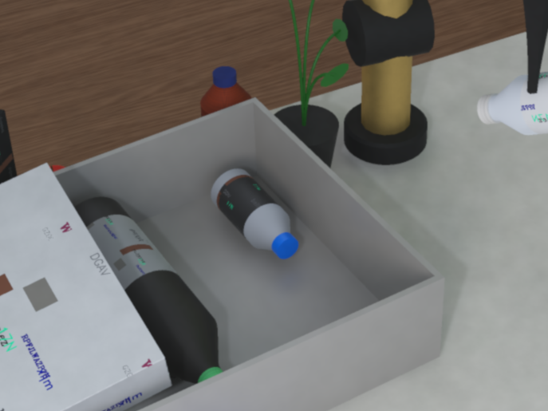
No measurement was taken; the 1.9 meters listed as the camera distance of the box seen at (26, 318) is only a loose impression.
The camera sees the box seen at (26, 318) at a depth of 1.42 meters.
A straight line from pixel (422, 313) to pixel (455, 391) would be 0.1 meters long.
